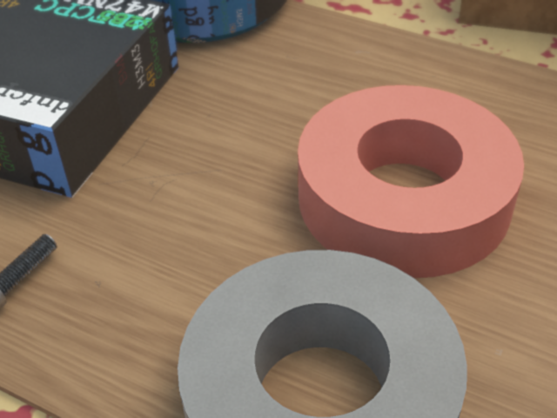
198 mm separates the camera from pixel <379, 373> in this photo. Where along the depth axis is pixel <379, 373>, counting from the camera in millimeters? It's 198 mm away.
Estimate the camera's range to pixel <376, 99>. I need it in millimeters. 254 mm.
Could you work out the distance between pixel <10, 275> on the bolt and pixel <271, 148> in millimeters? It comes to 95 mm.
